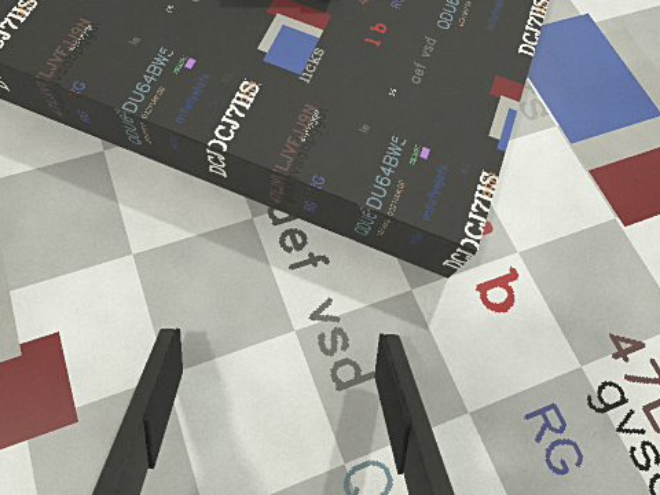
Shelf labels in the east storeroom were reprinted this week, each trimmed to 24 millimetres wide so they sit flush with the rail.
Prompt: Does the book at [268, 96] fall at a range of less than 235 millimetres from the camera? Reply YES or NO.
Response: YES.

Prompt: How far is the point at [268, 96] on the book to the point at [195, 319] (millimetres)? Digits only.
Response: 83

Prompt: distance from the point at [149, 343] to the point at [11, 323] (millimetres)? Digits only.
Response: 47

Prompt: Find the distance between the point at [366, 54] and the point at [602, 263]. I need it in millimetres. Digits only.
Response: 121

